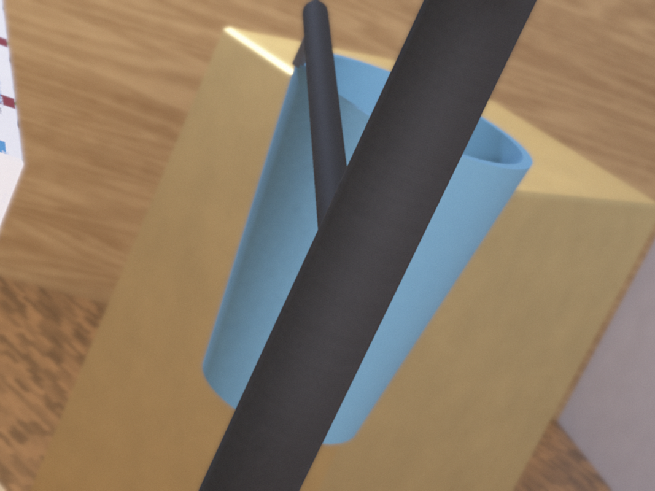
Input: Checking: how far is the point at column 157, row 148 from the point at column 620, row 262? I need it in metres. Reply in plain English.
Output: Somewhere around 1.804 metres.
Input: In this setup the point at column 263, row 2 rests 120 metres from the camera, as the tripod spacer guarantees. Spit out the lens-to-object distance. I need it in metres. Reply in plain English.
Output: I think there's been a mix-up: it looks like 3.253 metres, not 120 metres.
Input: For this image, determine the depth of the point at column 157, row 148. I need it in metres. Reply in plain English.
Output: The camera is 3.328 metres from the point at column 157, row 148.
